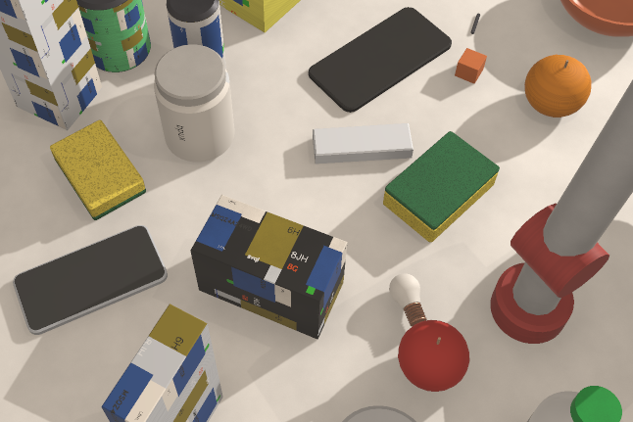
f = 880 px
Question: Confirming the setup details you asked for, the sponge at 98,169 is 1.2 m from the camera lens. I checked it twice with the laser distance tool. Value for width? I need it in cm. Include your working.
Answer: Distance = 120.0 cm (your figure)
Edge pixels: (71, 186), (124, 152)
Size in pixels = sqrt((124 - 71)^2 + (186 - 152)^2) = 63 px
True size = distance * size in pixels / focal length = 120.0 * 63 / 880 = 8.6 cm
